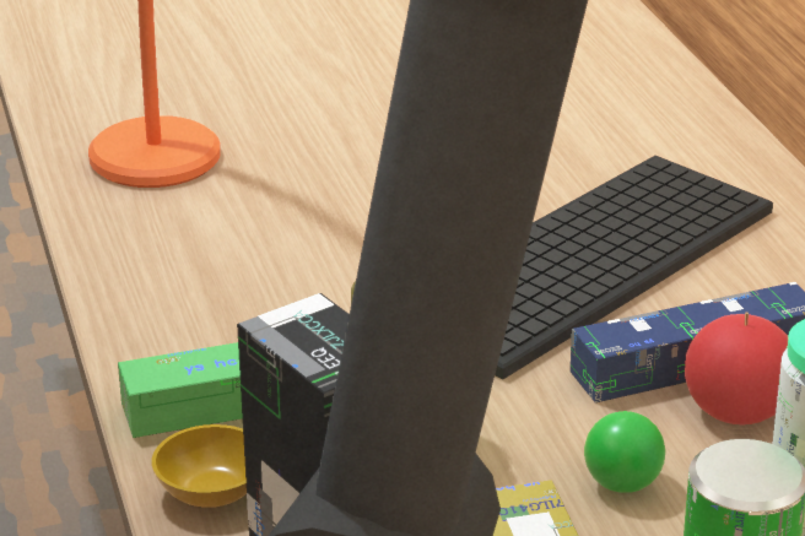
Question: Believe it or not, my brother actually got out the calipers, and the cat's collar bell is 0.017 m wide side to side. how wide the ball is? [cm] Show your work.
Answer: Distance ≈ 139.0 cm
Edges: (596, 423), (653, 480)
Span in the image = √((653 − 596)² + (480 − 423)²) = 81 px
Focal length ≈ 2020 px
True span = distance × span in the image ÷ focal length = 139.0 × 81 ÷ 2020 = 5.6 cm
